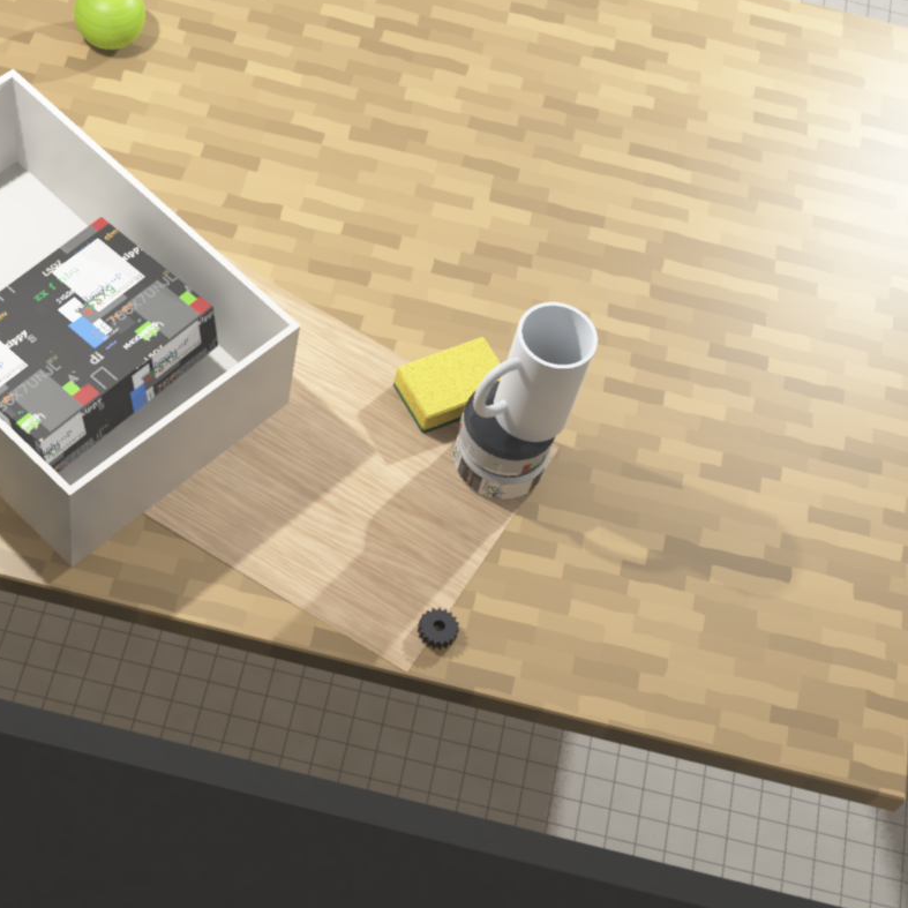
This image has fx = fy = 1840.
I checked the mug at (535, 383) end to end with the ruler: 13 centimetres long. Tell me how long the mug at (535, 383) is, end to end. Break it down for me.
Physical size = 13.0 cm (as stated)
So the length is 13.0 cm.
